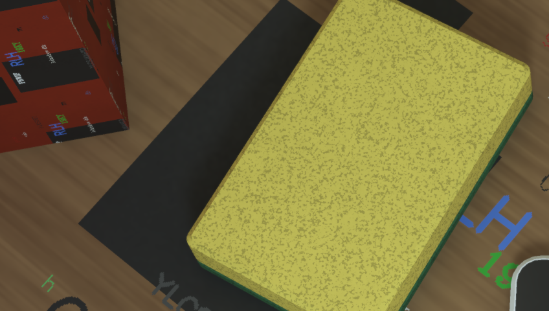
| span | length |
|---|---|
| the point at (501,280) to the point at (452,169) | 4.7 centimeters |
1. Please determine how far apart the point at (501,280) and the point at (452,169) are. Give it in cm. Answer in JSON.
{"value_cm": 4.7}
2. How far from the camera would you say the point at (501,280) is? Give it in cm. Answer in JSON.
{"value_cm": 84.9}
